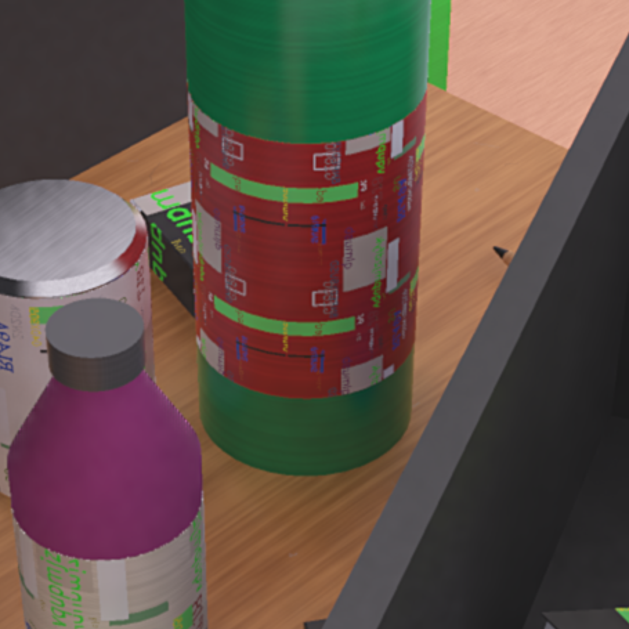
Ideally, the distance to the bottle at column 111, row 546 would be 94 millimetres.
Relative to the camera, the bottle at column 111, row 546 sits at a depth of 658 millimetres.
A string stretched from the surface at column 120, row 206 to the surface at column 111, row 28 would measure 382 millimetres.
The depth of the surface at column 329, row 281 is 789 millimetres.
